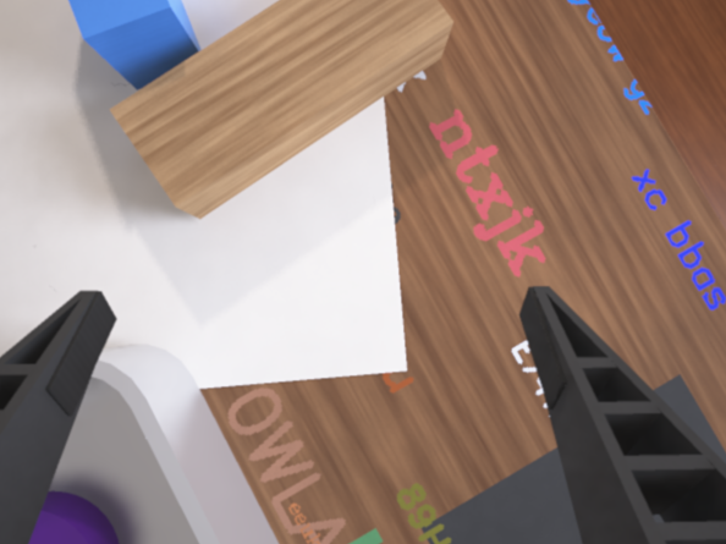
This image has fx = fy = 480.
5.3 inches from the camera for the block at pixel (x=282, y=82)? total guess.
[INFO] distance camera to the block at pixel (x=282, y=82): 8.2 inches
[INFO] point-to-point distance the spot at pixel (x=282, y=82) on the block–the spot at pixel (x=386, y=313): 4.6 inches
